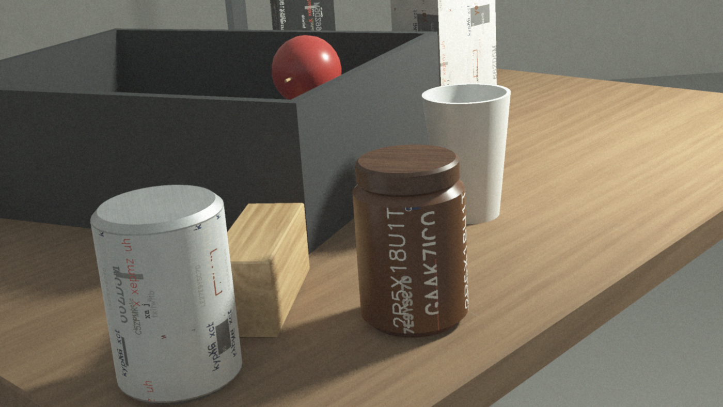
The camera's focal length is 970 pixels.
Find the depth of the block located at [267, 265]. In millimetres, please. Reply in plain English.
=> Close to 604 mm.
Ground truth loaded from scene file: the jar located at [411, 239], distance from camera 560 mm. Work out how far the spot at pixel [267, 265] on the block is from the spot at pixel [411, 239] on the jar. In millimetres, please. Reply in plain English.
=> It comes to 89 mm.
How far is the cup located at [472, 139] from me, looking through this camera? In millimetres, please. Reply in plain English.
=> It's 732 mm away.
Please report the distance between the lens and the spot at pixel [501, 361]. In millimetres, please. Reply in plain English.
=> That's 560 mm.
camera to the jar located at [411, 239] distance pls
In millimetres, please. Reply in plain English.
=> 560 mm, as you mentioned.
